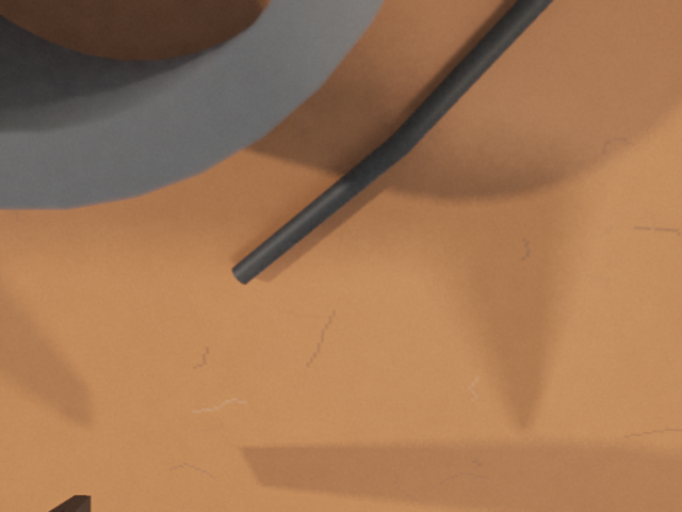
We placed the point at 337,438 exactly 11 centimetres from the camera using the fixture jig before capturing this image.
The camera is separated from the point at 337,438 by 11 centimetres.
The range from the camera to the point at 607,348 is 10 centimetres.
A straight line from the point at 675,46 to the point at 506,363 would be 5 centimetres long.
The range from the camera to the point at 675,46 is 8 centimetres.
